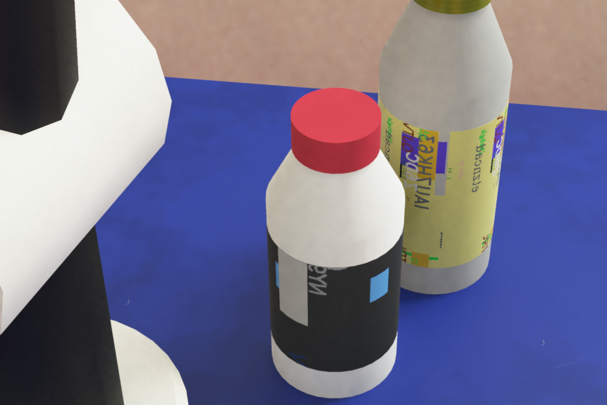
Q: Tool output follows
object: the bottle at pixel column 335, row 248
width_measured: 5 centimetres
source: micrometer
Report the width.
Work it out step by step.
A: Real span ≈ 5.0 cm (from the question)
No estimate is needed, so the answer is 5.0 cm.
